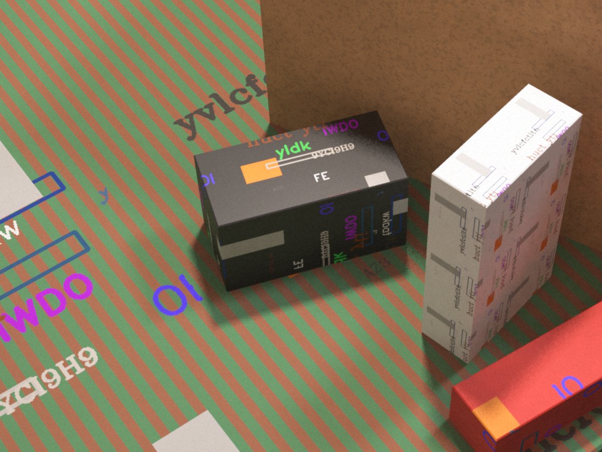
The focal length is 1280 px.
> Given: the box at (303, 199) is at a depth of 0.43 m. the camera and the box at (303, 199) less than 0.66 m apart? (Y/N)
Y
